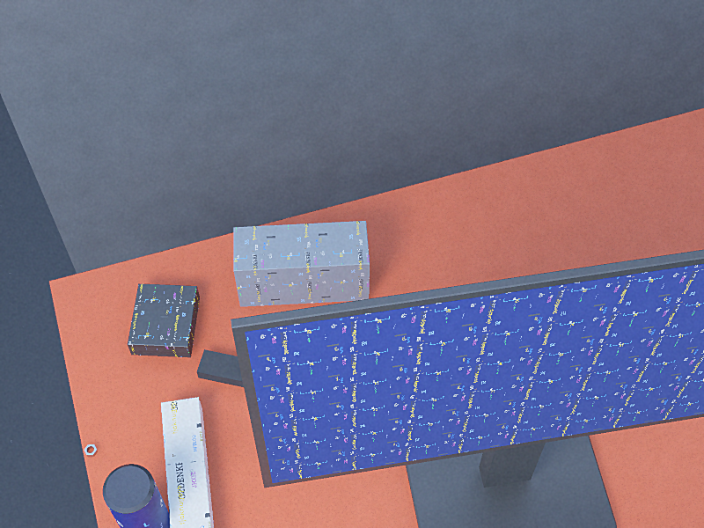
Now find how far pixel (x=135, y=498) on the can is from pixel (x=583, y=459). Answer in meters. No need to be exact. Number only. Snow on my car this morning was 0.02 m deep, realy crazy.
0.51
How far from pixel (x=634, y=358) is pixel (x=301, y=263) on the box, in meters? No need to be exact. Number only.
0.46
